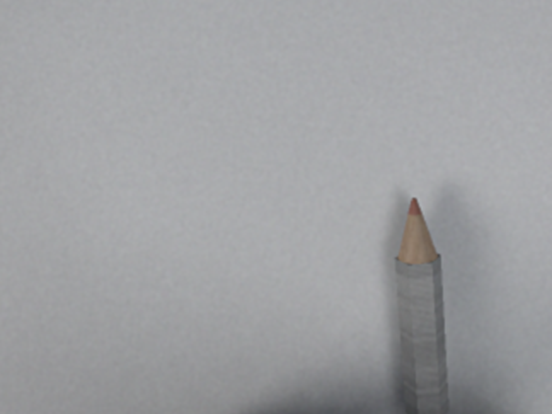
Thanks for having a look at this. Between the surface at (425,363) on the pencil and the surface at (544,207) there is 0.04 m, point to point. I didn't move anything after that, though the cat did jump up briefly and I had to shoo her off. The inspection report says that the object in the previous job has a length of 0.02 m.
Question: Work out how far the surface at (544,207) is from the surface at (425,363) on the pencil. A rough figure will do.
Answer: 0.04 m.

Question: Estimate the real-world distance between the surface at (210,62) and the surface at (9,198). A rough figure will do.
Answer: 0.05 m.

